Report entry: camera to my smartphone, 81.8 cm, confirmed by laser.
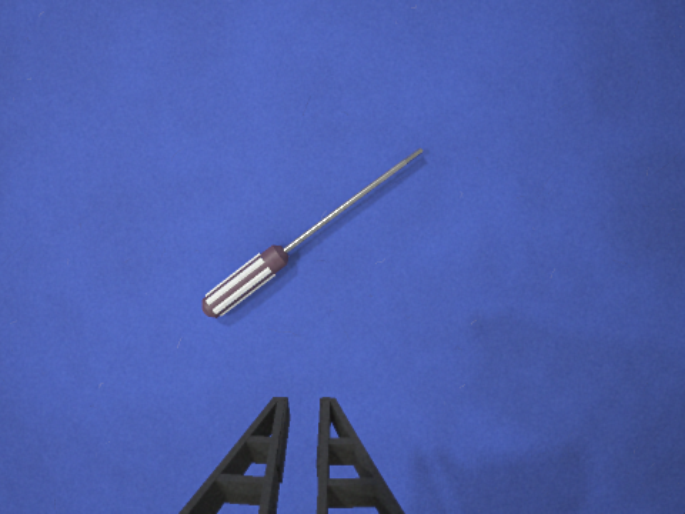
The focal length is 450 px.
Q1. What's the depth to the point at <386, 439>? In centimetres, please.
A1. ~23.2 cm

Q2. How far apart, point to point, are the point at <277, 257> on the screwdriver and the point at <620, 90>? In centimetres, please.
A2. ~21.9 cm

